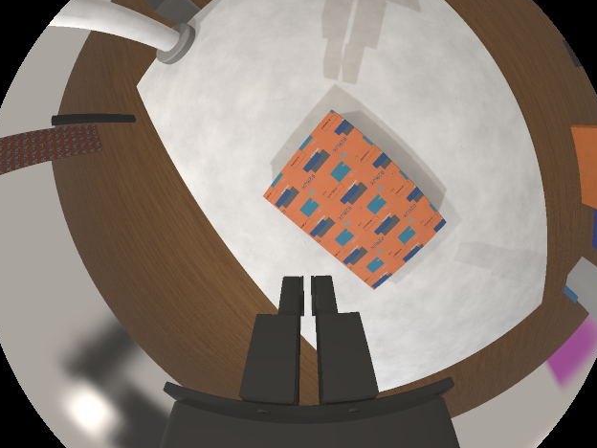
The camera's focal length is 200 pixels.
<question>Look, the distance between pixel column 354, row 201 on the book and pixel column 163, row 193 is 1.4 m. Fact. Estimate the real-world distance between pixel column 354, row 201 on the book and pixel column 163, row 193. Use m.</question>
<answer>Straight line: 1.4 m.</answer>
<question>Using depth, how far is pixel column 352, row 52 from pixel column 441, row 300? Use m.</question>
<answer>It comes to 0.407 m.</answer>
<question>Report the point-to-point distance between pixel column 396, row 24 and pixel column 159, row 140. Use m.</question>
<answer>Straight line: 1.438 m.</answer>
